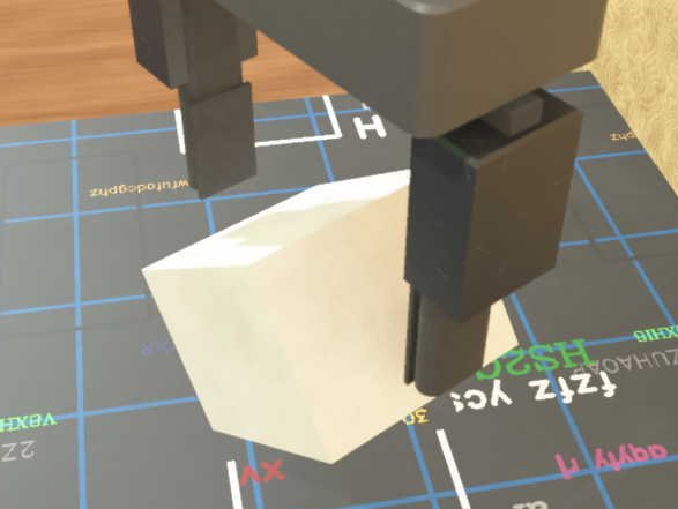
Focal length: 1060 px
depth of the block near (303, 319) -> about 27 centimetres
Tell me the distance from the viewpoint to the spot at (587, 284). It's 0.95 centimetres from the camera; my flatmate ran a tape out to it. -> 0.95 centimetres can't be right. It looks like about 44 centimetres.
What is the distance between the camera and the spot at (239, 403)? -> about 30 centimetres
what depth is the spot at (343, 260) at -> about 27 centimetres
